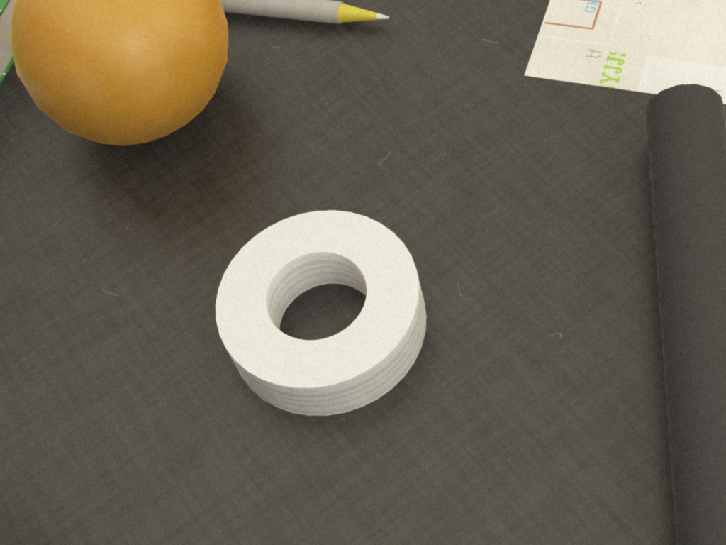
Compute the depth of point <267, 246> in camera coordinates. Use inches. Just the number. 14.9
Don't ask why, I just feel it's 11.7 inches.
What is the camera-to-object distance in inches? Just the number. 14.9
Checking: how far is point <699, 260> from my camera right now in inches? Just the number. 13.4
